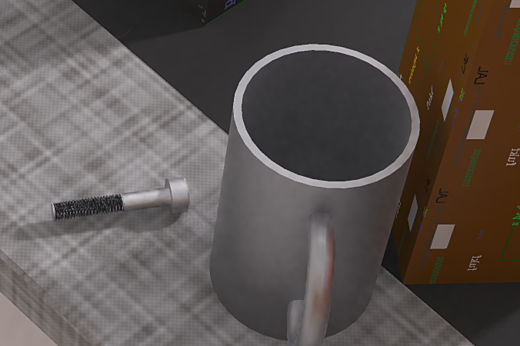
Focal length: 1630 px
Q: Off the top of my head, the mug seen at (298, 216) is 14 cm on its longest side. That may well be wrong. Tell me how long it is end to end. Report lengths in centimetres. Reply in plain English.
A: Looks like 12 cm.
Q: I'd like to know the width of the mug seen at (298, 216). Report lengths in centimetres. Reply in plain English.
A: Around 6.6 cm, I'd say.
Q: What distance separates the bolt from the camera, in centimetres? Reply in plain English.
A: It's about 67.4 cm away.
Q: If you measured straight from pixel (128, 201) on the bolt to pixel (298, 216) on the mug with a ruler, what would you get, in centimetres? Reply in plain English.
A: Straight line: 10.9 cm.
